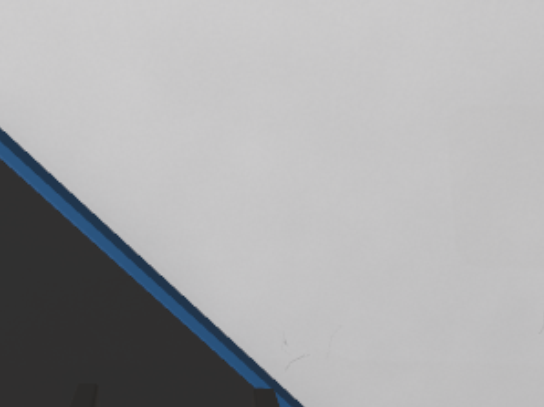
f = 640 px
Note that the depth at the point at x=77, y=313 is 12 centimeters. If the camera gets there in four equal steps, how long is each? It works out to 3 centimeters.
